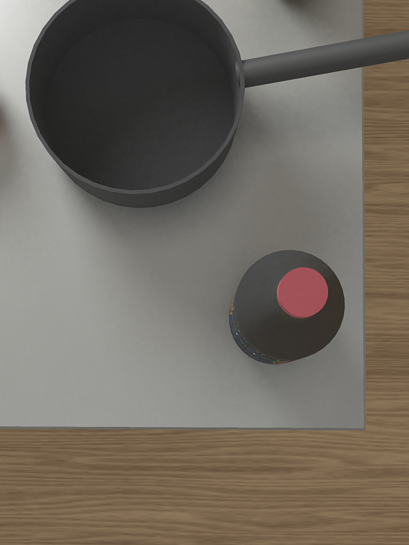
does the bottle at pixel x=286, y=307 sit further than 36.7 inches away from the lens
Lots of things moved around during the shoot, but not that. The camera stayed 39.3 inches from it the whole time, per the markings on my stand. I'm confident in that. Yes.
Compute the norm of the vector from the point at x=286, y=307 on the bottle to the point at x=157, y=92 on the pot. 18.5 inches.
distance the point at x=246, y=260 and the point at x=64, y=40 11.8 inches.
